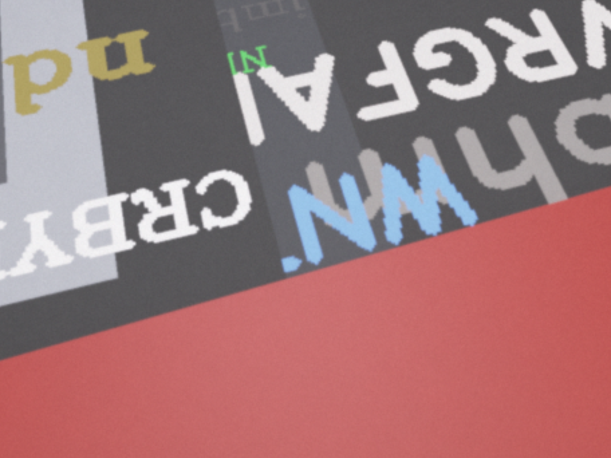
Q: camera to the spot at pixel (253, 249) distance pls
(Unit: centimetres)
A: 13.1 cm
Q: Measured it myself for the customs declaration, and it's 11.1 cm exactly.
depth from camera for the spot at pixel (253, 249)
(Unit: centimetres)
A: 11.1 cm
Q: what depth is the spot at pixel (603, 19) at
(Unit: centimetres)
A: 13.2 cm
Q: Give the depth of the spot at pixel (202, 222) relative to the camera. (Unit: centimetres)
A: 11.4 cm
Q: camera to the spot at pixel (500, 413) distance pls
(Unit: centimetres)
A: 9.2 cm
